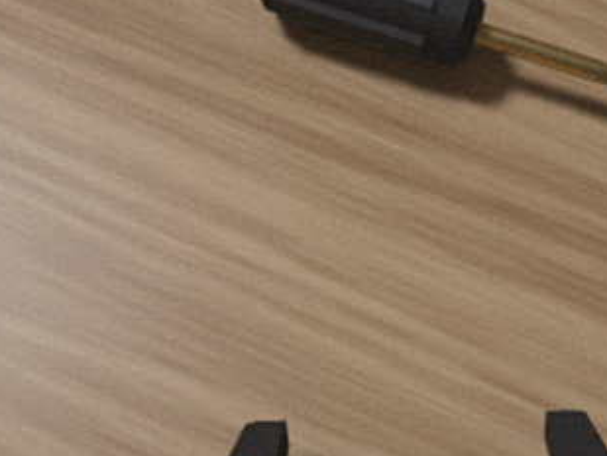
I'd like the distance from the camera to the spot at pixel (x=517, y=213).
~15.8 centimeters

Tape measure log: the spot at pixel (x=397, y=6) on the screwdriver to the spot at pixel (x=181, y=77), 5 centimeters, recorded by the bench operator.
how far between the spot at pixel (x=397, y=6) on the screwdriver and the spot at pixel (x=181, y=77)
5 centimeters

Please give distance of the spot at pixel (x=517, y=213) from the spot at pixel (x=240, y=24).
~7.6 centimeters

